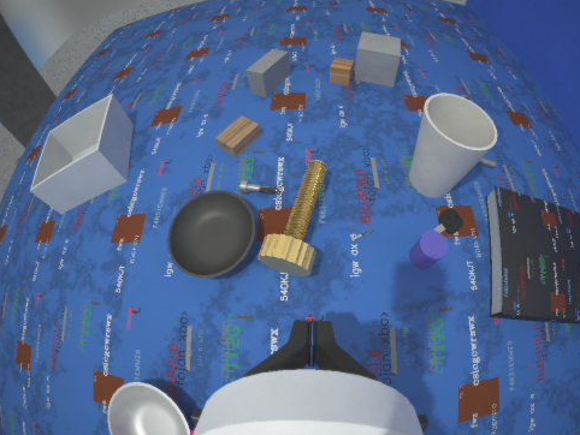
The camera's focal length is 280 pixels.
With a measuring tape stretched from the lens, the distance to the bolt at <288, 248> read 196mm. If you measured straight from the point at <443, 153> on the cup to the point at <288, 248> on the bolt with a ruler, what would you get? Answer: It comes to 139mm.
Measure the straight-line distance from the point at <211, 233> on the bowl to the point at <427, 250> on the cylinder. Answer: Straight line: 188mm.
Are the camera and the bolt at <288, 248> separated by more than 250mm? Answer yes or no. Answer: No
